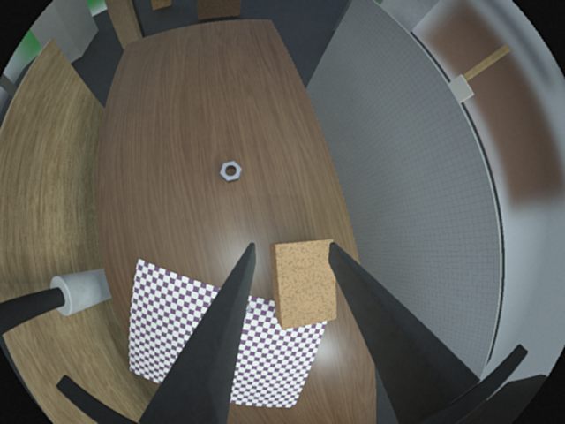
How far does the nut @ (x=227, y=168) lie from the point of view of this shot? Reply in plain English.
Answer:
About 32.3 centimetres.
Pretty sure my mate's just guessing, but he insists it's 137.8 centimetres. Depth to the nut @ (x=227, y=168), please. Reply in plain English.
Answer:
Depth: 32.3 centimetres.
